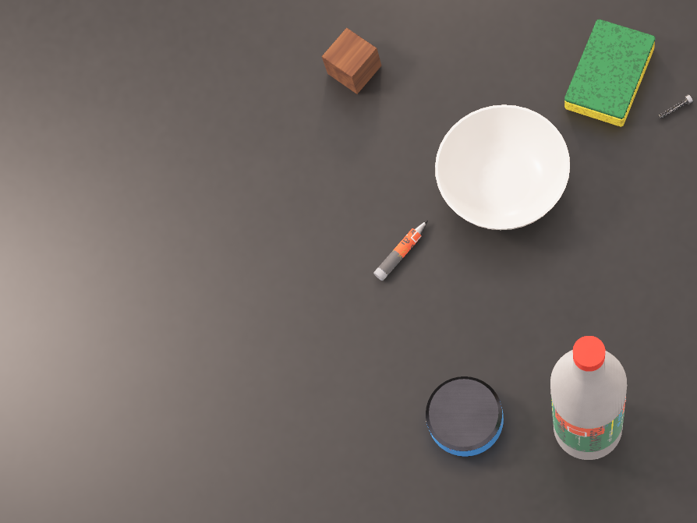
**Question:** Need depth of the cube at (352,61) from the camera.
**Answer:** 6.1 ft

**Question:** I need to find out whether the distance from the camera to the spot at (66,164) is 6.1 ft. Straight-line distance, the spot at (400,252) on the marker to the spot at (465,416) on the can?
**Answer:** 0.7 ft

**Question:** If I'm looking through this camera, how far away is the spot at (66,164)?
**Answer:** 6.3 ft

